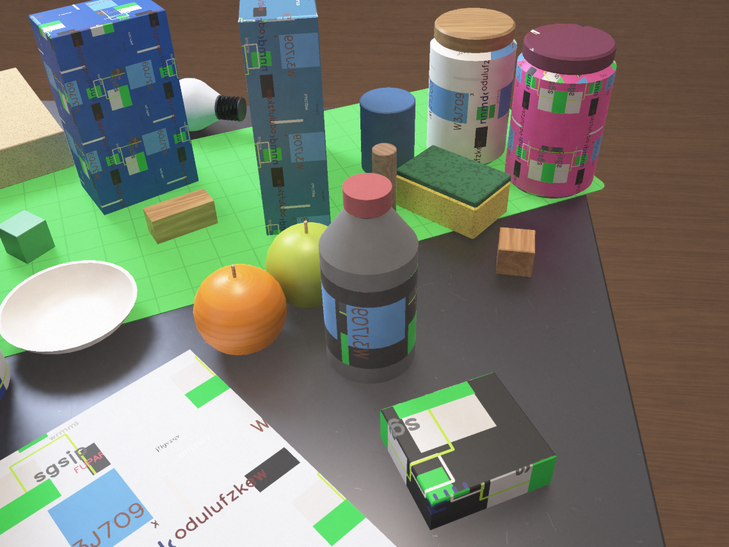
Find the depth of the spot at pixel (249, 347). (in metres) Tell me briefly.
Around 0.505 meters.
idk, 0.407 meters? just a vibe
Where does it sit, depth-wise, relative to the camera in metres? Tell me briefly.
0.505 meters from the camera.
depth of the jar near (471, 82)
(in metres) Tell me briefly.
Depth: 0.657 meters.
